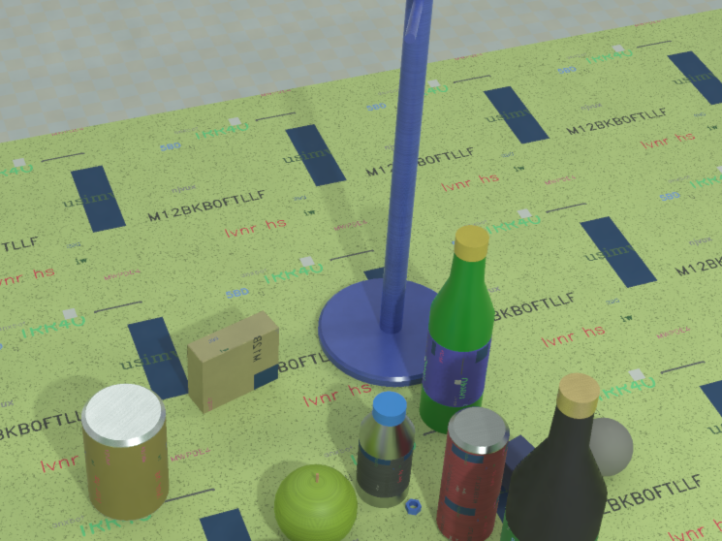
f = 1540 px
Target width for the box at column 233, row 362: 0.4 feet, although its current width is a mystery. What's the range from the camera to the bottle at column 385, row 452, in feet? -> approximately 4.5 feet
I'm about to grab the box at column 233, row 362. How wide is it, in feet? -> approximately 0.3 feet
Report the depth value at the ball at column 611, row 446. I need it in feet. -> approximately 4.7 feet
